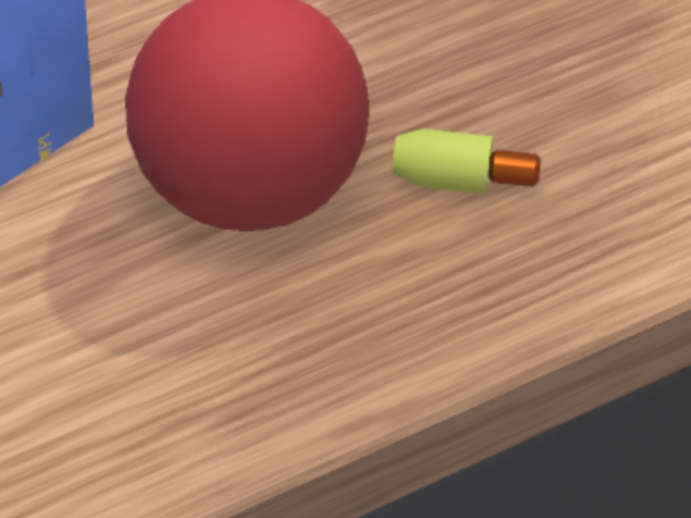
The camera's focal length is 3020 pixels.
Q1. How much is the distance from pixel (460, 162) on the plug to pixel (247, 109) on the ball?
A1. around 7.4 cm

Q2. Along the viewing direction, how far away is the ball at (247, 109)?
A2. around 77.5 cm

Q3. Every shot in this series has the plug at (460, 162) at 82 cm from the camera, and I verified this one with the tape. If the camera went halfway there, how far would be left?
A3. 41 cm

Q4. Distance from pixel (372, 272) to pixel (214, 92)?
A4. around 7.3 cm

